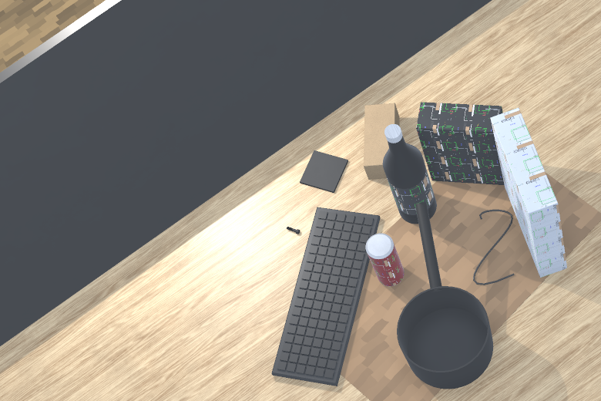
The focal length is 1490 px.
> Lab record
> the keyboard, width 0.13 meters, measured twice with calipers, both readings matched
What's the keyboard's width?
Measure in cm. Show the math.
Physical span = 13.0 cm (from the question)
Answer: 13.0 cm
